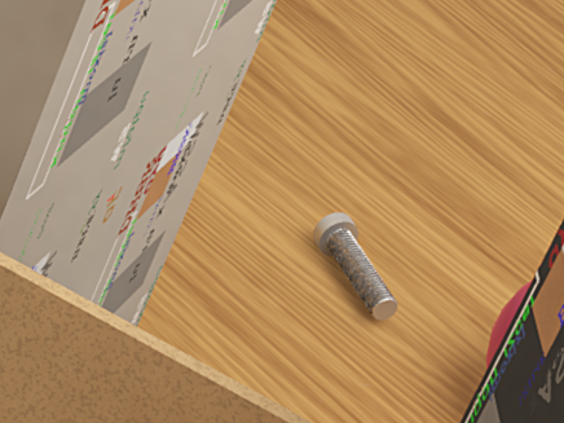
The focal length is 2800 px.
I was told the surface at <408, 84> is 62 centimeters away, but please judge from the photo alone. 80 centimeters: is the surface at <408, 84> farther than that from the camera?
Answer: Yep.
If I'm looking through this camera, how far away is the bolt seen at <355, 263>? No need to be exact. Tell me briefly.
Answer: Maybe 99 centimeters.
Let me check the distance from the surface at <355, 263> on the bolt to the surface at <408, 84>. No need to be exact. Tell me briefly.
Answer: Just about 18 centimeters.
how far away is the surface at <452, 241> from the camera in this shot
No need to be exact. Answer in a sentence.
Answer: It's roughly 105 centimeters from the lens.
